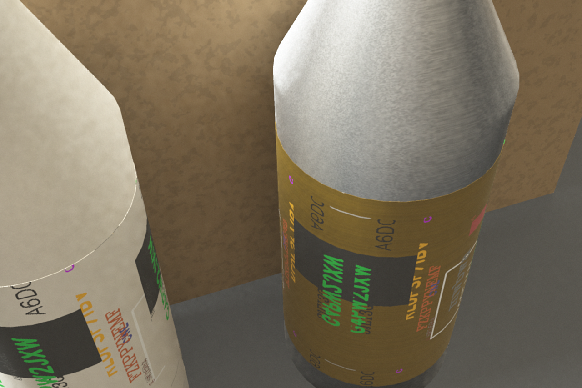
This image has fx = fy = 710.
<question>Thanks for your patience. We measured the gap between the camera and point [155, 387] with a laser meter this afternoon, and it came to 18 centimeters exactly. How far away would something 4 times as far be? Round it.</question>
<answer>It works out to 72 centimeters.</answer>
